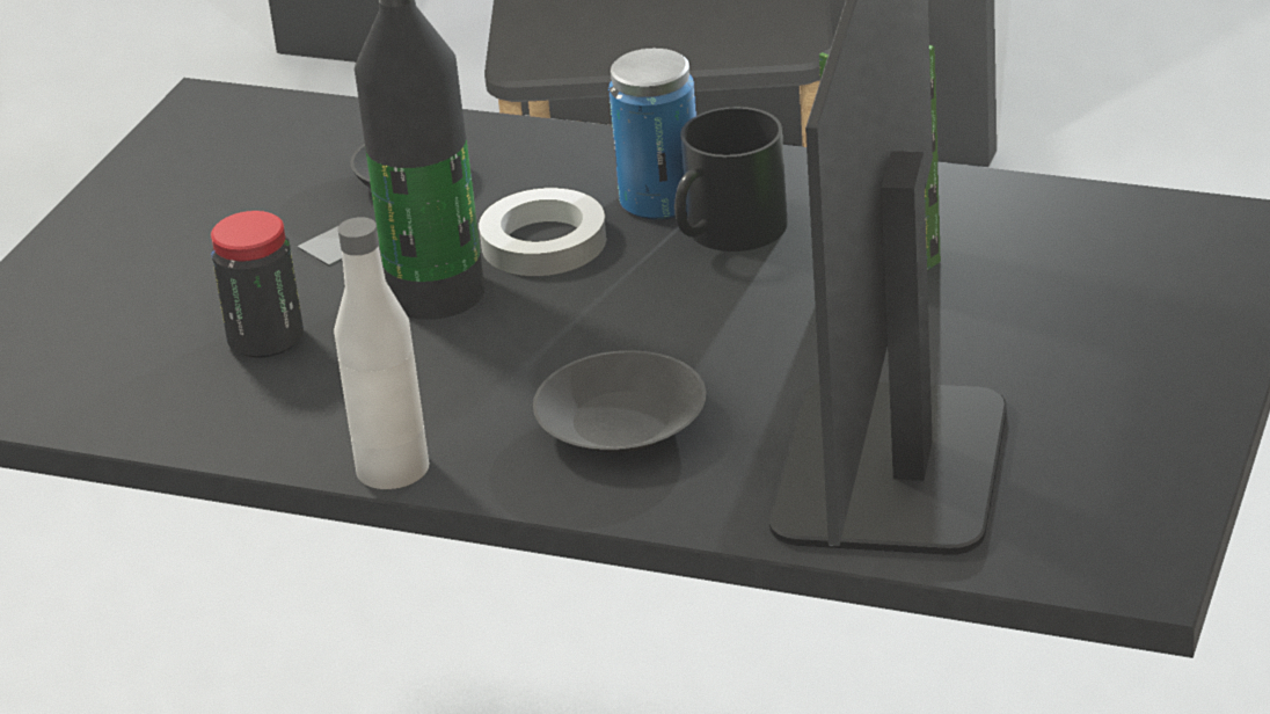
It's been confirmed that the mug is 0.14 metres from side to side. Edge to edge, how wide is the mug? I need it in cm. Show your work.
Actual size ≈ 14.0 cm (from the question)
So the width is 14.0 cm.
